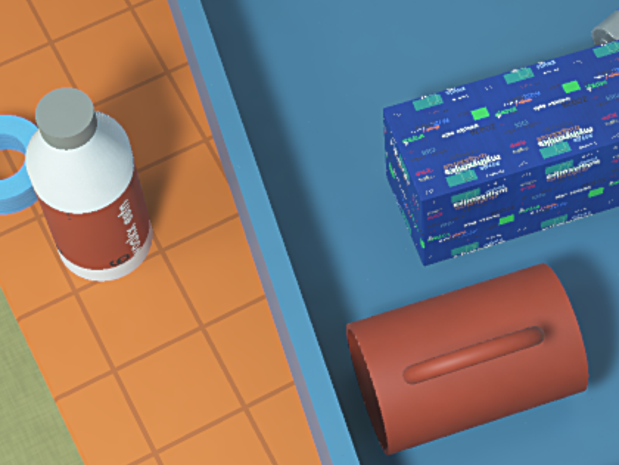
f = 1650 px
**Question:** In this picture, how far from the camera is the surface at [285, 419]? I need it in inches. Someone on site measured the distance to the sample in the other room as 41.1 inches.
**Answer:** 36.7 inches

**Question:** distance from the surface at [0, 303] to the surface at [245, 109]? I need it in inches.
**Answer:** 30.2 inches

